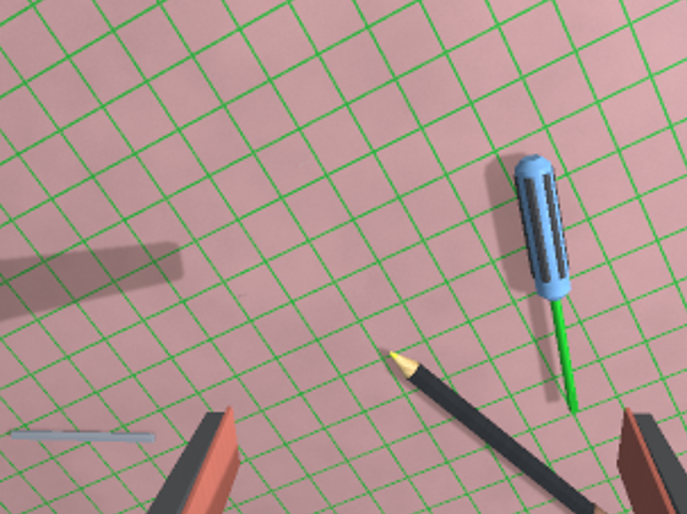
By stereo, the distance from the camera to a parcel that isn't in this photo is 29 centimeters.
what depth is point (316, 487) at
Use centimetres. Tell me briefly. About 30.8 centimeters from the camera.
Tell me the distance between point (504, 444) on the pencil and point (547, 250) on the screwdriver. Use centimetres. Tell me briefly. approx 9.1 centimeters
